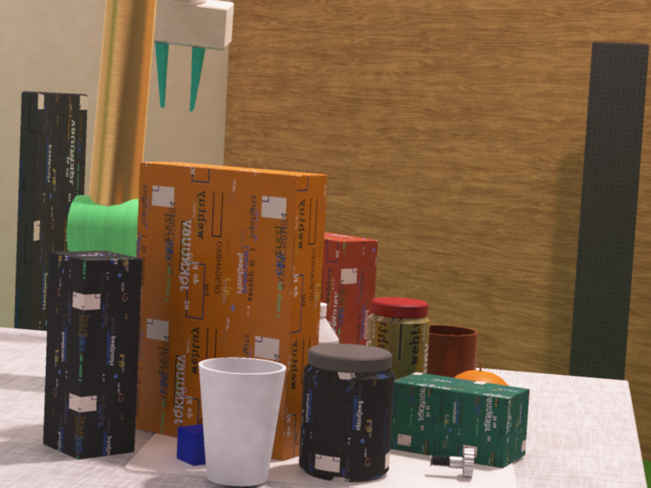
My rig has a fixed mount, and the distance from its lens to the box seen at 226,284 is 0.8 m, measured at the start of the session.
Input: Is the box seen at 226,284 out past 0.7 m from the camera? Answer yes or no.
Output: yes
